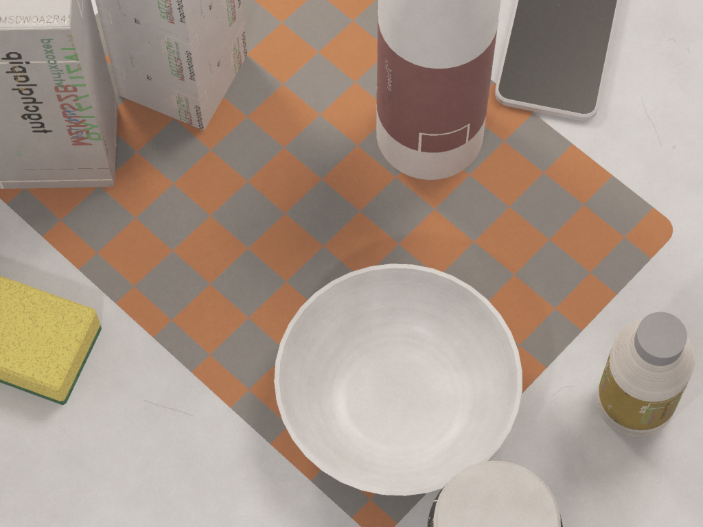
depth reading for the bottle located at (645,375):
107.7 cm
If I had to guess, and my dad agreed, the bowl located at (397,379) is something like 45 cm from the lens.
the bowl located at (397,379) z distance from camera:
116.9 cm
